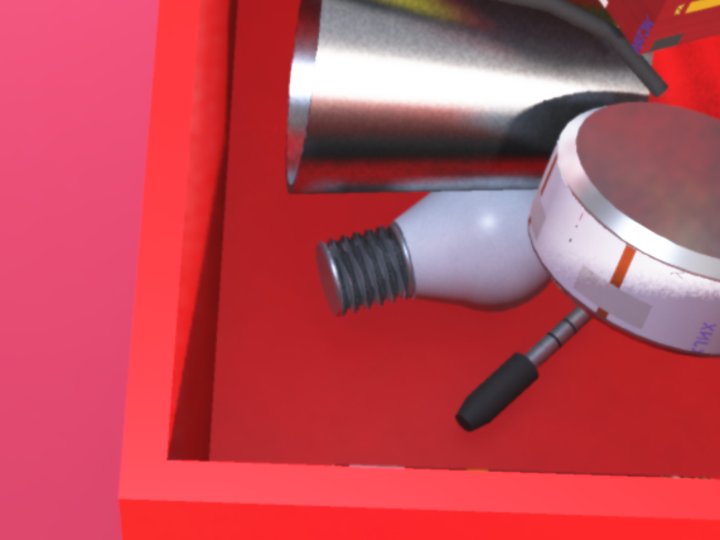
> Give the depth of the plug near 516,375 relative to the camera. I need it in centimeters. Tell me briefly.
It's about 89.9cm away.
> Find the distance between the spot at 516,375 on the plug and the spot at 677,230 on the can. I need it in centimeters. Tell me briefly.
They're about 12.5cm apart.
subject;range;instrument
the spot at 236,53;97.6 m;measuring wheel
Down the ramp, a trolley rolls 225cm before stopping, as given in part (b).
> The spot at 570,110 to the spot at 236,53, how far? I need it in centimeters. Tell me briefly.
approx 16.9cm
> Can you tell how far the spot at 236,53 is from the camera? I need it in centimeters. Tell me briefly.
About 97.6cm, going by the photo. Is 97.6 m a typo?
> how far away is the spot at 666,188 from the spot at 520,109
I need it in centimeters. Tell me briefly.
Around 6.1cm.
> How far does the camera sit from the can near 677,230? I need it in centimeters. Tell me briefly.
Around 78.9cm.
